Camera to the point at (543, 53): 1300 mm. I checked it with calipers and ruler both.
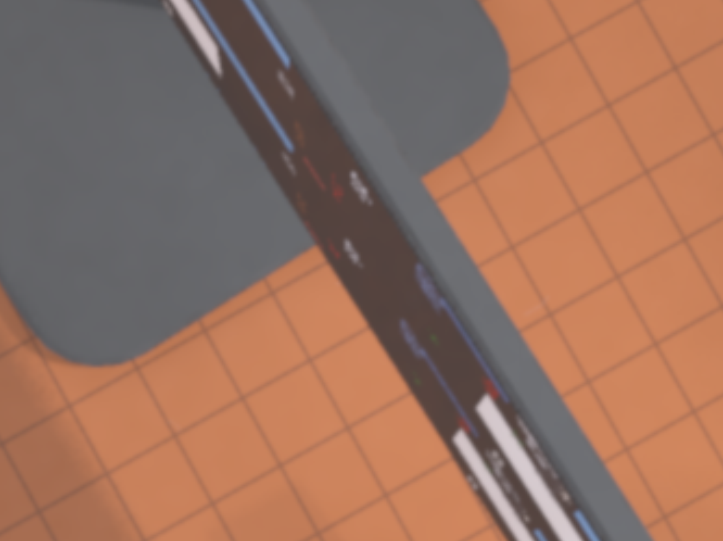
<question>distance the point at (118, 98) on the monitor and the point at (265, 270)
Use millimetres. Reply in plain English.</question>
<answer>A string stretched from the point at (118, 98) on the monitor to the point at (265, 270) would measure 69 mm.</answer>
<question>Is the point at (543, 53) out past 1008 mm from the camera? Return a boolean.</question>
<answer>true</answer>
